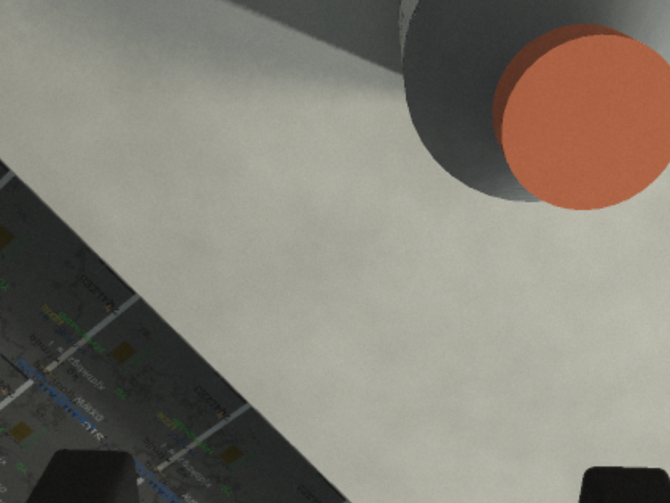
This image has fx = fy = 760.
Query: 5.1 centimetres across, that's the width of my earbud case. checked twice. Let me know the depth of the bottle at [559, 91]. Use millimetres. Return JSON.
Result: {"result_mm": 125}
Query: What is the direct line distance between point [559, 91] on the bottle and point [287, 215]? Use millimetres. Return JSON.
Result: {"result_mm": 185}
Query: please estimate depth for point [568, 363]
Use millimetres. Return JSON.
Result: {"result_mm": 320}
